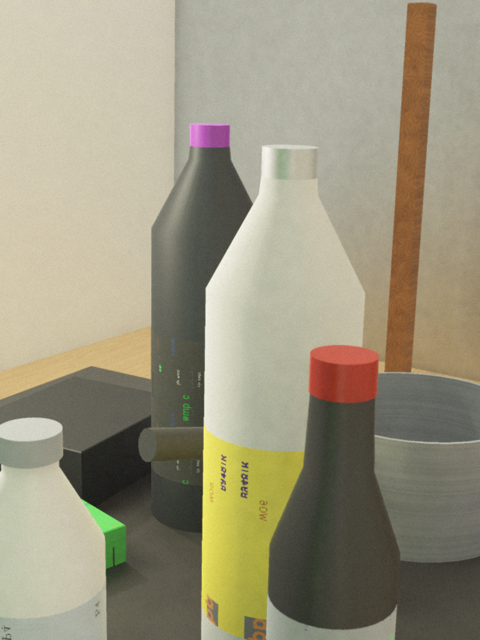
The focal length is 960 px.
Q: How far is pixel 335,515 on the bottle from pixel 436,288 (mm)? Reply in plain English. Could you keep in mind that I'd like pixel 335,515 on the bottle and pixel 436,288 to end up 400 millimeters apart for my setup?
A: Between pixel 335,515 on the bottle and pixel 436,288, the distance is 3810 millimeters.
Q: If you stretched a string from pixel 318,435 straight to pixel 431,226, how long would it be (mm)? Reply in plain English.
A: The Euclidean distance from pixel 318,435 to pixel 431,226 measures 3784 millimeters.
